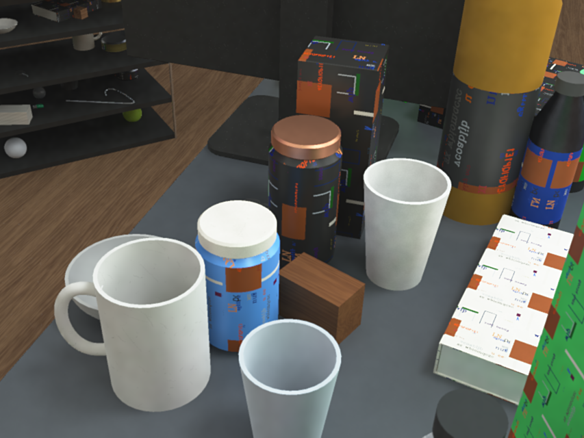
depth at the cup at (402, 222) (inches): 23.9
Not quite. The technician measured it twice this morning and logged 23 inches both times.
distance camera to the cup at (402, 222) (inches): 23
